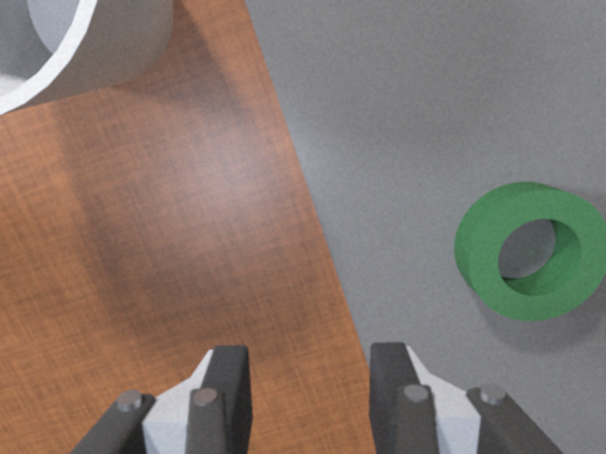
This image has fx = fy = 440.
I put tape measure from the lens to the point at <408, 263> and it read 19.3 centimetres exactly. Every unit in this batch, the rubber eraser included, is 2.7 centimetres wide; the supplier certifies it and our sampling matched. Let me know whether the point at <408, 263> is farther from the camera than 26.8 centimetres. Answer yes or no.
no
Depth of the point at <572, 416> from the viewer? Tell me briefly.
The camera is 21.2 centimetres from the point at <572, 416>.
